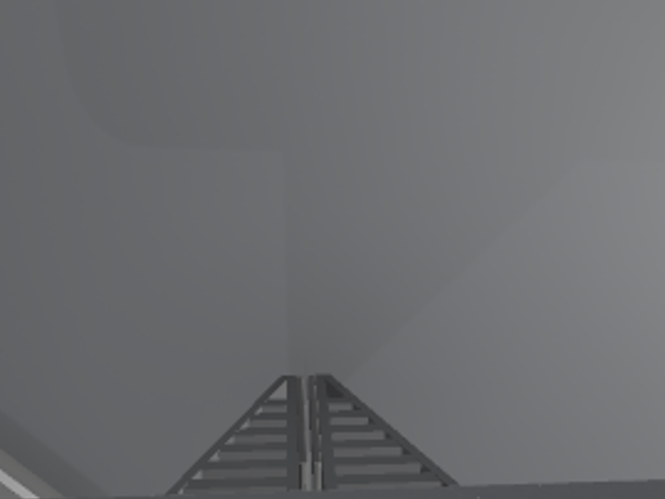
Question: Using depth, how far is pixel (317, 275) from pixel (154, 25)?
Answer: 5.7cm

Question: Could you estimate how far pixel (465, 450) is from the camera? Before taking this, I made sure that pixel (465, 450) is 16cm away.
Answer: 16cm

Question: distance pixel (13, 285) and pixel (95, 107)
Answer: 4.5cm

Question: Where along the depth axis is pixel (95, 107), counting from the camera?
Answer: 11.8cm

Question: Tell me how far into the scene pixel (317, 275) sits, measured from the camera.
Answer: 13.6cm

